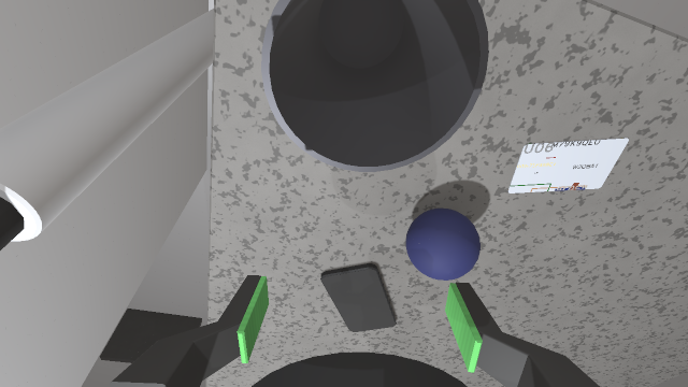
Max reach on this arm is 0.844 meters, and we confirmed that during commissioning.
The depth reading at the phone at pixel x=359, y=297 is 0.394 meters.
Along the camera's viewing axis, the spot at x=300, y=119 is 0.145 meters out.
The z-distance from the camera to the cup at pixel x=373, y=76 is 0.206 meters.
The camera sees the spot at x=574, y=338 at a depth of 0.486 meters.
